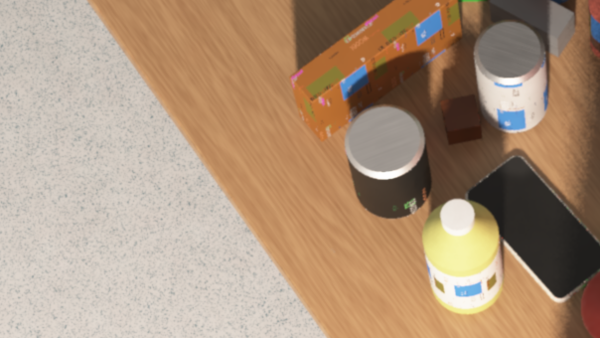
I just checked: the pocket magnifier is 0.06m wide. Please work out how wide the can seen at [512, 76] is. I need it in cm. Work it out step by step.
Distance from the camera ≈ 265.4 cm
Endpoints: (477, 79), (545, 73)
Apparent span = √((545 − 477)² + (79 − 73)²) = 68 px
Focal length ≈ 2870 px
True span = distance from the camera × apparent span ÷ focal length = 265.4 × 68 ÷ 2870 = 6.3 cm
